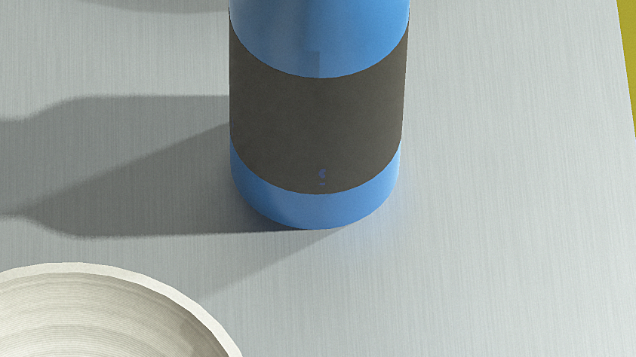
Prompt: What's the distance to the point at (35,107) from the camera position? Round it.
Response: 83 centimeters

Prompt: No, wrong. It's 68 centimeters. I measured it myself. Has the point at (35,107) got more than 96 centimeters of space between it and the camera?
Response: no

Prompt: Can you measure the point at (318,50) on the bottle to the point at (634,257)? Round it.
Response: 9 centimeters

